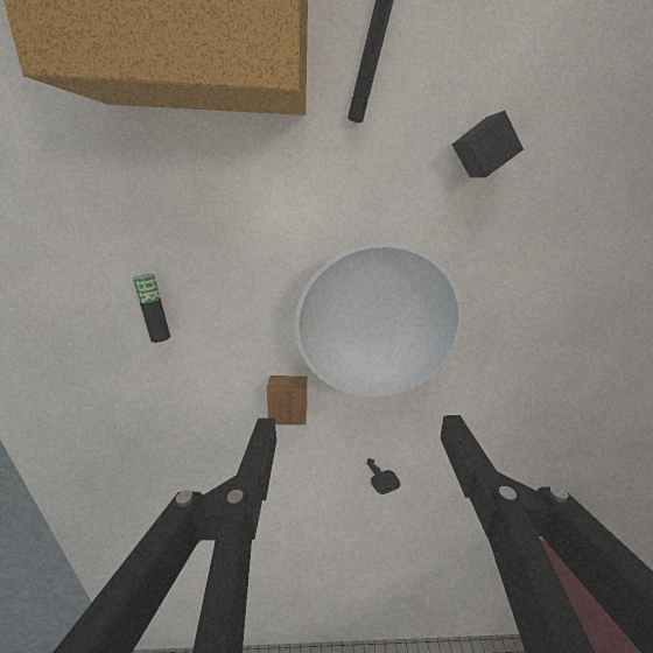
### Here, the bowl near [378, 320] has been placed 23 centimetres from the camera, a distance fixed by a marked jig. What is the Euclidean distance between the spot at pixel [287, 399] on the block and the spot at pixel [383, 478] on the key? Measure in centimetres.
I get 12 centimetres.

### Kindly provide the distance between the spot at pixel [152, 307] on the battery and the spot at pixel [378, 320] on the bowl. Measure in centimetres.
It comes to 14.7 centimetres.

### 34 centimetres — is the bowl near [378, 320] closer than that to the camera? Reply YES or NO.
YES

